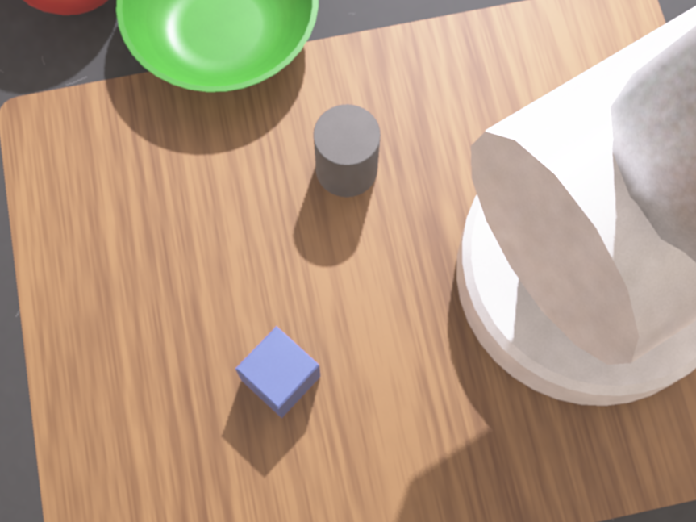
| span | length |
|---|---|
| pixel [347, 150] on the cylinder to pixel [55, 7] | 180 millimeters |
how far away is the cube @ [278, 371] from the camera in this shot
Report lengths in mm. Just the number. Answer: 468
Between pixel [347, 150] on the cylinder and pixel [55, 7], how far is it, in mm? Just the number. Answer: 180
